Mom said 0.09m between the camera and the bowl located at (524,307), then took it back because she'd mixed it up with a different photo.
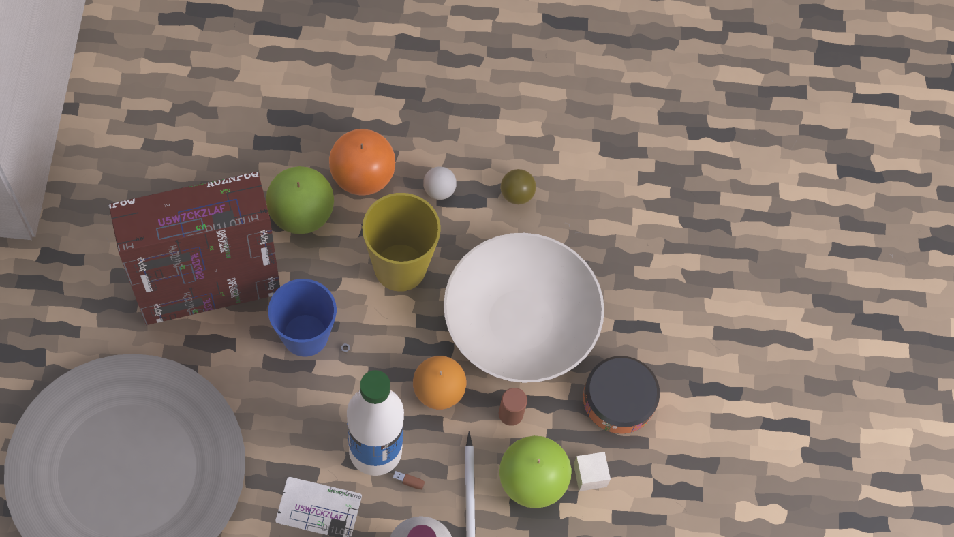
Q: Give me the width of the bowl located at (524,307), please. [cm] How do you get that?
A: Distance from the camera ≈ 184.3 cm
Edges: (452, 272), (595, 343)
Span in the image = √((595 - 452)² + (343 - 272)²) = 160 px
Focal length ≈ 1600 px
True span = distance from the camera · span in the image / focal length = 184.3 · 160 / 1600 = 18.4 cm
